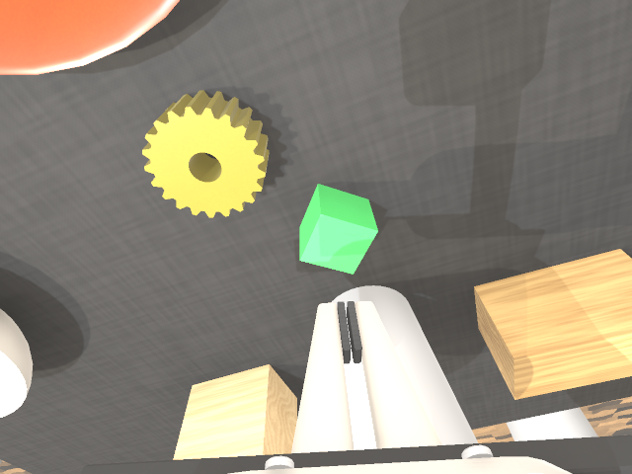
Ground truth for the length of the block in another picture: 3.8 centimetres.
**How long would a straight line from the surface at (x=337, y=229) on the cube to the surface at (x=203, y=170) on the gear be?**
5.5 centimetres

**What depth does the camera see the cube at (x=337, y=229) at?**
13.6 centimetres

